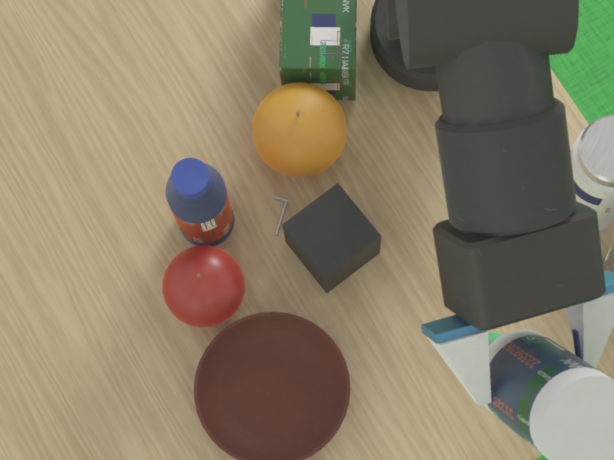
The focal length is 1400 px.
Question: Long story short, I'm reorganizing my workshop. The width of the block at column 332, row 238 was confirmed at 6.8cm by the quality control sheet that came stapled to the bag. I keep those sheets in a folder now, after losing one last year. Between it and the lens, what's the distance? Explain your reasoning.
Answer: Physical span: about 6.8 cm (as stated)
Opposite edges: (301, 262), (362, 213)
Span in the image = sqrt((362 - 301)^2 + (262 - 213)^2) = 78 px
Distance from the camera = focal length * physical span / span in the image = 1400 * 6.8 / 78 = 122.1 cm
